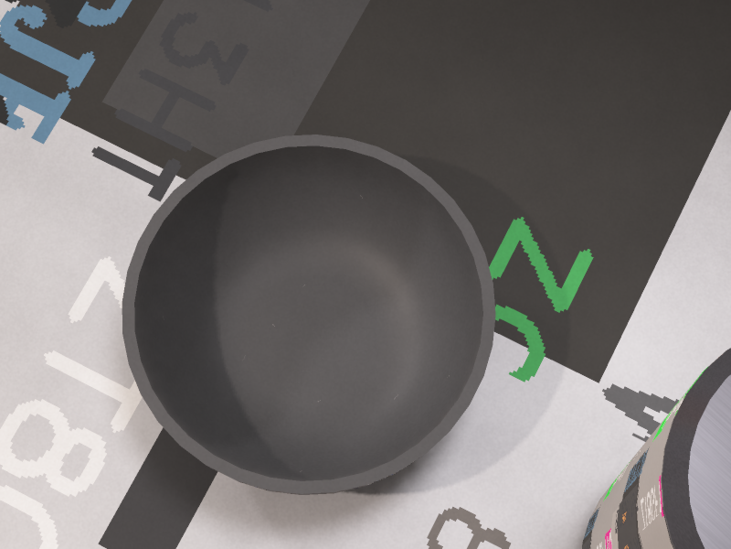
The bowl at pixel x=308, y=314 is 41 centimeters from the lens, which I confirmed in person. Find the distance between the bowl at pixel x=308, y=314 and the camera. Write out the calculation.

Distance = 41.0 cm (given)
So the depth is 41.0 cm.
